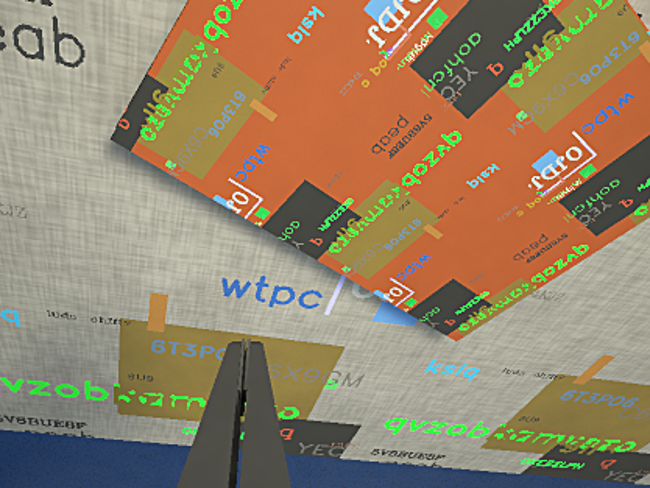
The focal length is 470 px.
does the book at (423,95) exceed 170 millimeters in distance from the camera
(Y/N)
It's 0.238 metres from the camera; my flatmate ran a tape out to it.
Y
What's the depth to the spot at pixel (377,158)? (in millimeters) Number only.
256
